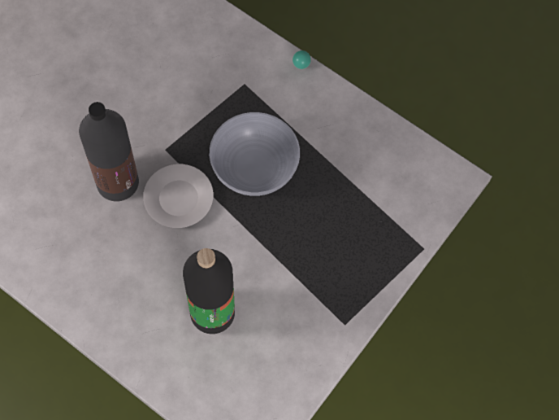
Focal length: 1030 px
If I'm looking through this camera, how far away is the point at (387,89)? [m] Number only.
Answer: 3.3
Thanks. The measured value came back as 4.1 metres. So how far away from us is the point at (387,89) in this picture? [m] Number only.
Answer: 4.1
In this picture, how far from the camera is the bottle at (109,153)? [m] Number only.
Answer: 2.4
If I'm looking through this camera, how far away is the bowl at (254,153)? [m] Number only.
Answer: 2.7
